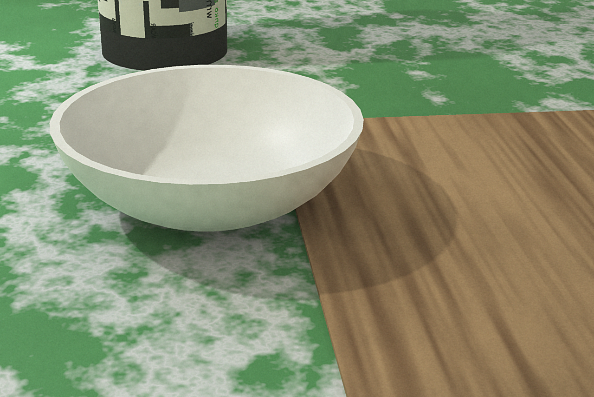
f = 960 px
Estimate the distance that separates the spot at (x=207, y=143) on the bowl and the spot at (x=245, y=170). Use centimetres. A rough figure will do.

approximately 2cm

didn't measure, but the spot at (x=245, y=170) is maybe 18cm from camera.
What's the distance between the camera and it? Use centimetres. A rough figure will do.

approximately 32cm

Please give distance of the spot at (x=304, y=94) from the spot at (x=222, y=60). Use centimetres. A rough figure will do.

approximately 12cm

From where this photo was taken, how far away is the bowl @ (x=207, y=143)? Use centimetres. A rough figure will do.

approximately 34cm

